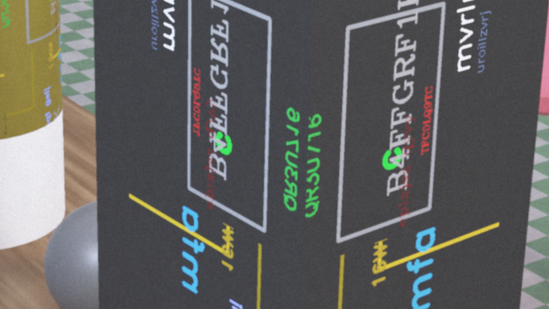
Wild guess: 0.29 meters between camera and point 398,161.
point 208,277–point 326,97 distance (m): 0.058
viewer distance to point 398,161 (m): 0.322
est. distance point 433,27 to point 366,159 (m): 0.029
